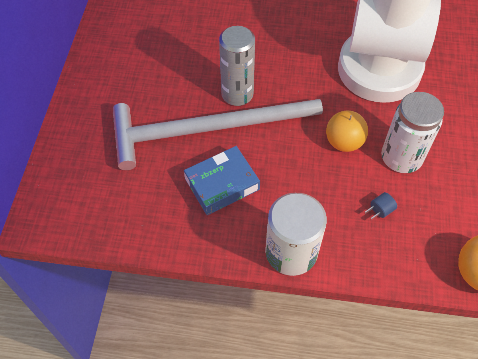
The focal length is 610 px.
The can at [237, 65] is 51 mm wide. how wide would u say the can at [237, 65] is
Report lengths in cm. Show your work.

Actual size ≈ 5.1 cm (your figure)
No estimate is needed, so the answer is 5.1 cm.
